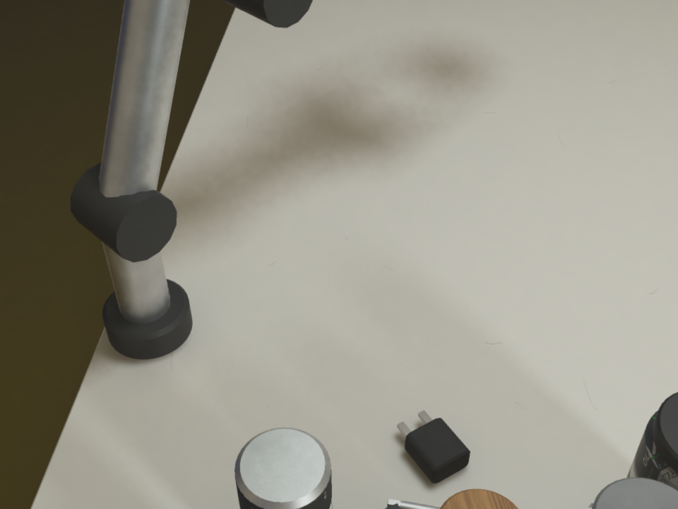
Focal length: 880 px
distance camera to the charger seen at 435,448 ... 0.724 metres.
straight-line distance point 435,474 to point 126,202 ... 0.332 metres.
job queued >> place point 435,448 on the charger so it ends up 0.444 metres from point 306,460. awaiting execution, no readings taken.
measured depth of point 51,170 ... 2.287 metres.
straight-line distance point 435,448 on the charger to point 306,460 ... 0.159 metres.
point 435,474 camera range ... 0.714 metres.
